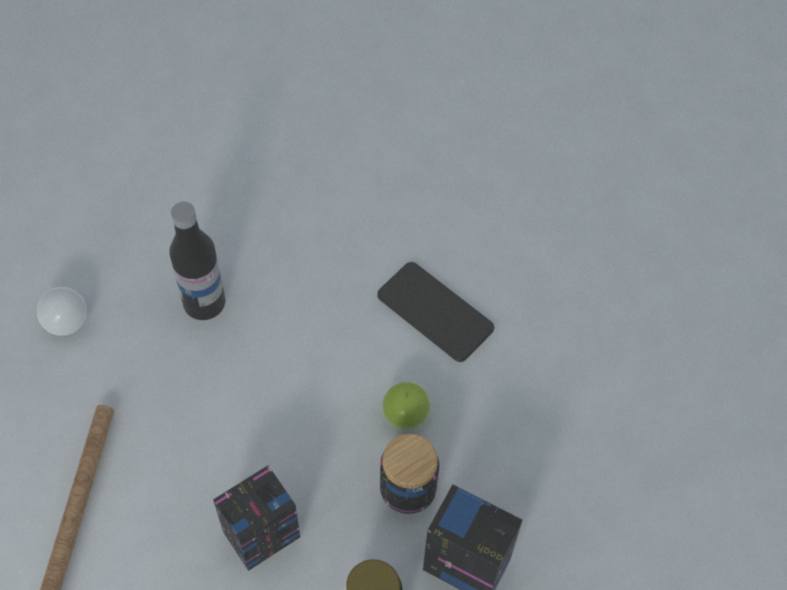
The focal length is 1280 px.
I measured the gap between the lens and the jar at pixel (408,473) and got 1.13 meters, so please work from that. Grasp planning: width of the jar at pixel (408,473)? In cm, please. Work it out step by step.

Distance = 113.0 cm (from the question)
Edges: (380, 473), (438, 473)
Apparent span = 438 - 380 = 58 px
Physical span = distance * apparent span / focal length = 113.0 * 58 / 1280 = 5.1 cm
